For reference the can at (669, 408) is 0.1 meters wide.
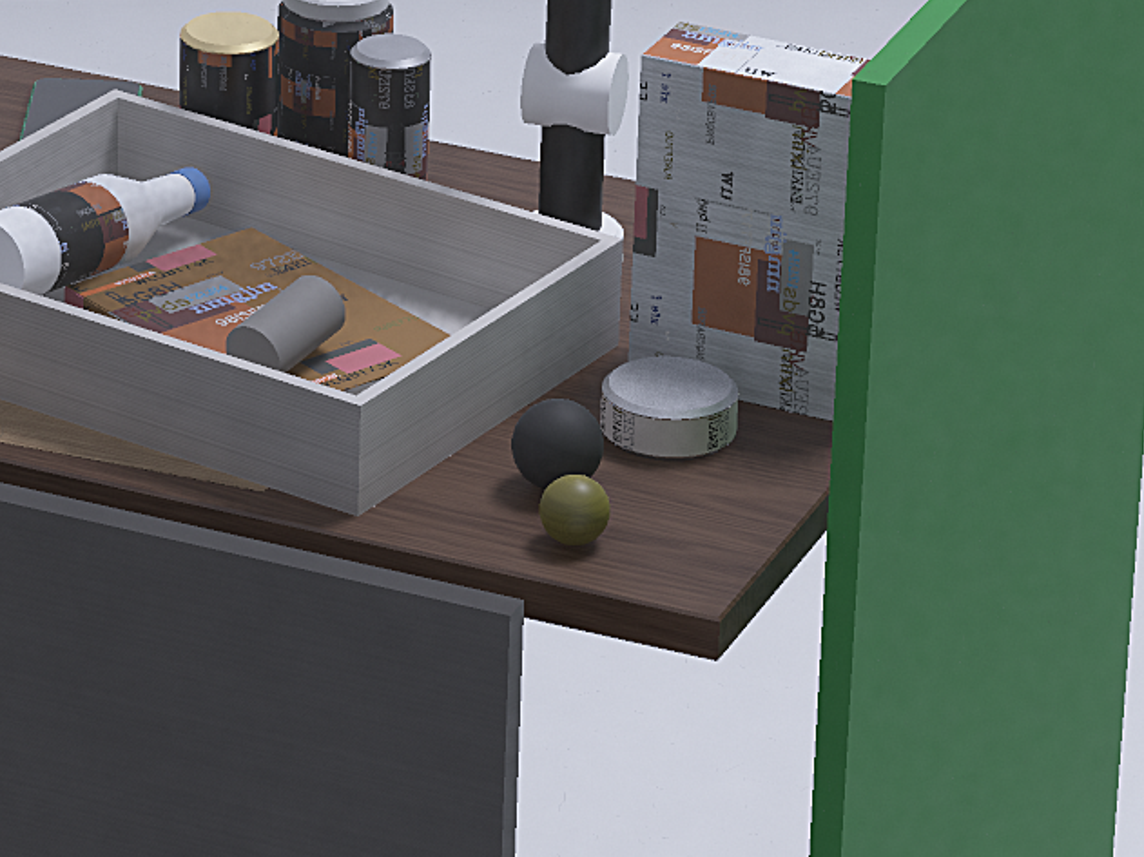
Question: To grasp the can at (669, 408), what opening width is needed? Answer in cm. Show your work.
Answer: Actual size = 10.0 cm (from the question)
No estimate is needed, so the answer is 10.0 cm.
